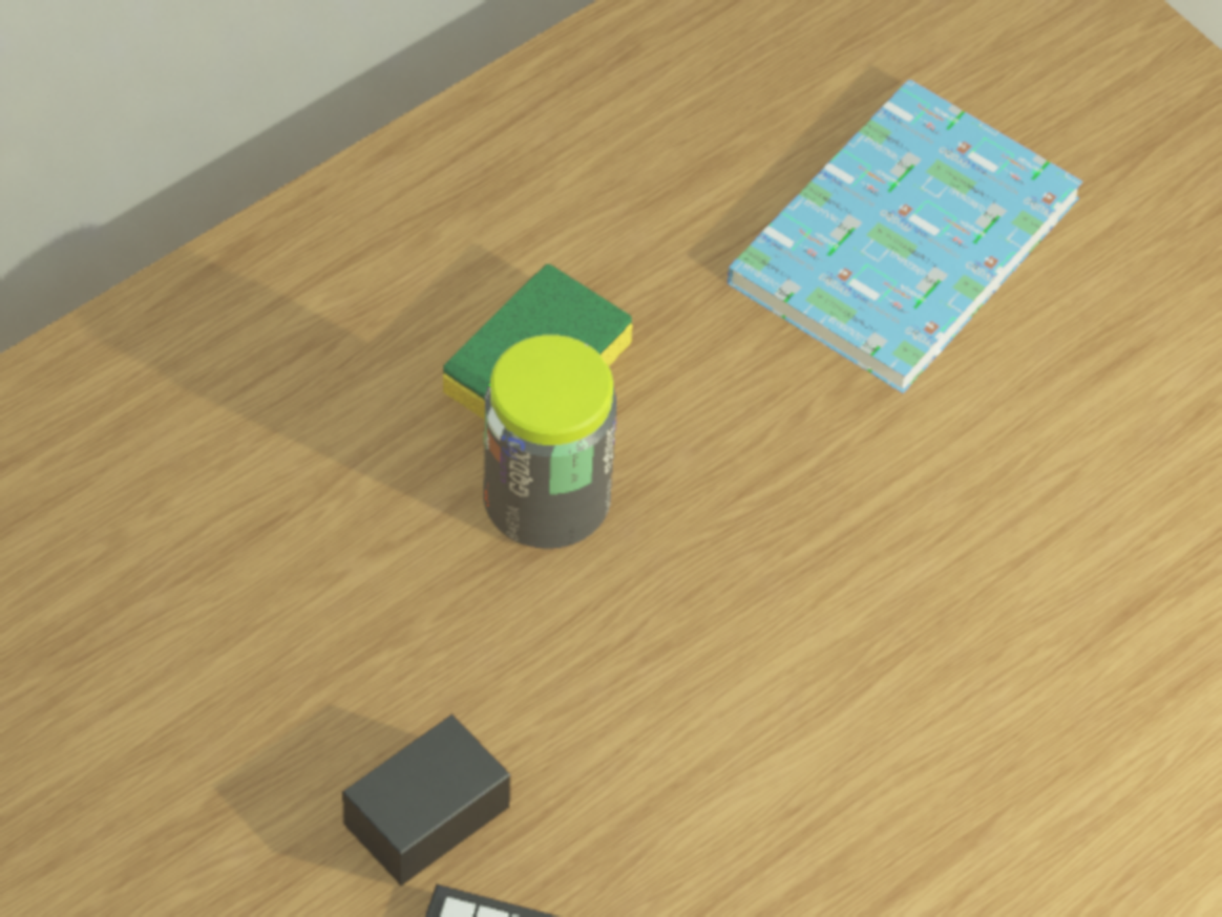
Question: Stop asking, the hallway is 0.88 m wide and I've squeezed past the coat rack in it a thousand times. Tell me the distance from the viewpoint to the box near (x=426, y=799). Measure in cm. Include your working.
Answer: Actual span ≈ 6.1 cm
Endpoints: (395, 755), (459, 843)
Span in the image = √((459 − 395)² + (843 − 755)²) = 109 px
Focal length ≈ 3950 px
Distance = focal length × actual span ÷ span in the image = 3950 × 6.1 ÷ 109 = 221.1 cm
